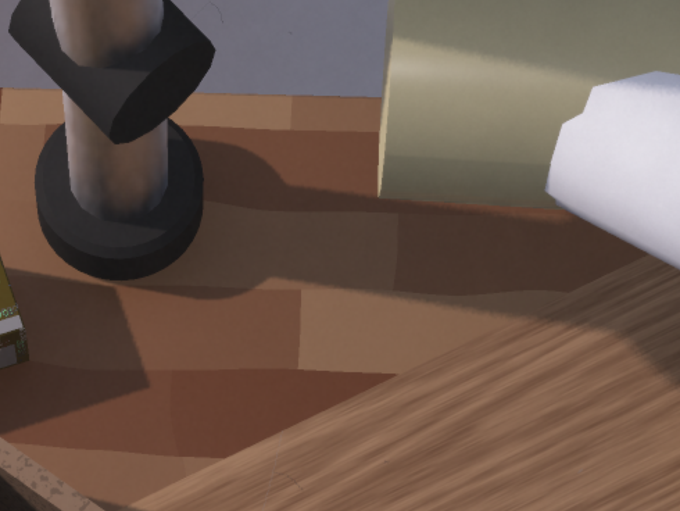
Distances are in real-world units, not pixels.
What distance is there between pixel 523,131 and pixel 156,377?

Approximately 0.3 meters.

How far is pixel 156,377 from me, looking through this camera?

Approximately 1.53 meters.

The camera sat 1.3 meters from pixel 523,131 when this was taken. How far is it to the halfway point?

0.65 meters.

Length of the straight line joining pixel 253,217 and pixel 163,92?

Approximately 0.19 meters.

